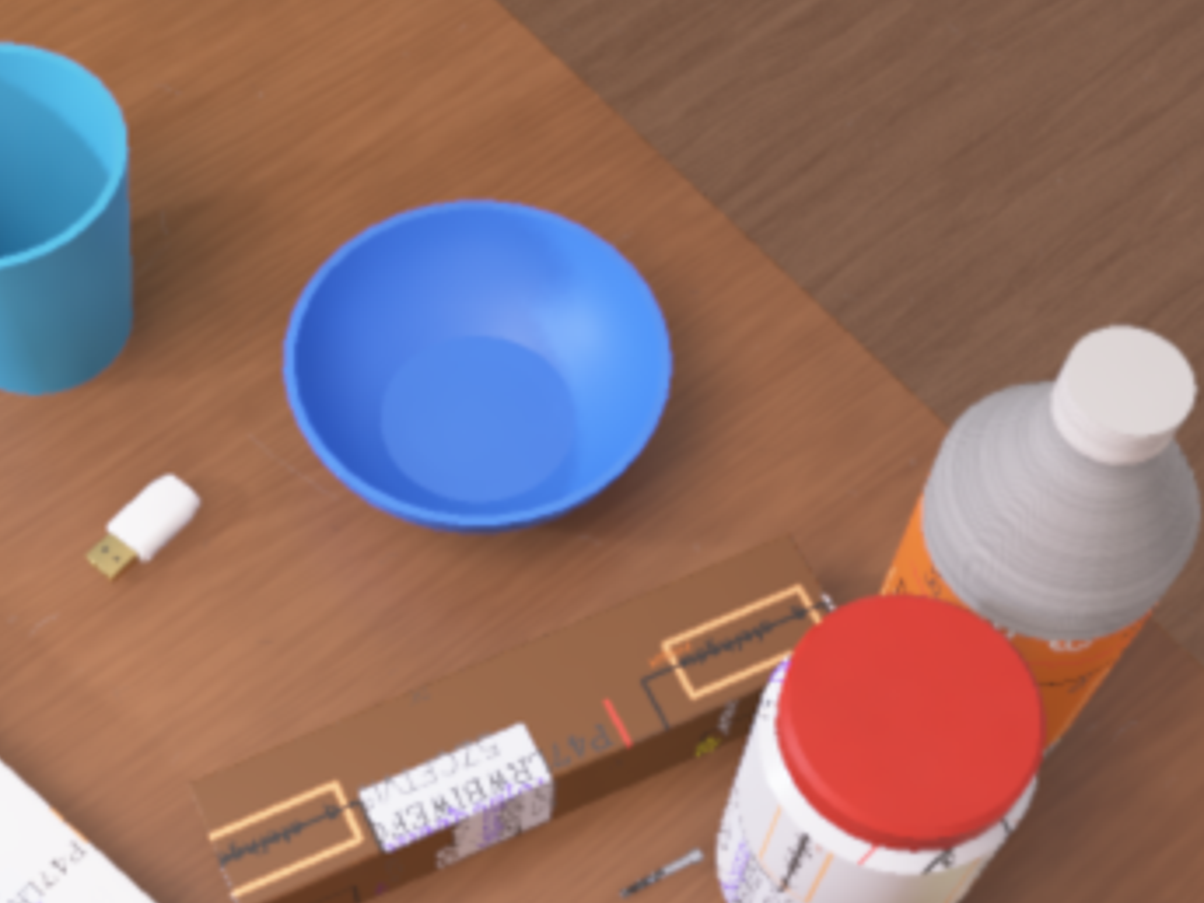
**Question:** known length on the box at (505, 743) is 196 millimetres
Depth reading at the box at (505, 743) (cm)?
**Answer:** 54.5 cm

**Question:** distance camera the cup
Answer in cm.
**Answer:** 63.3 cm

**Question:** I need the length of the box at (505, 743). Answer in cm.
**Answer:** 19.6 cm

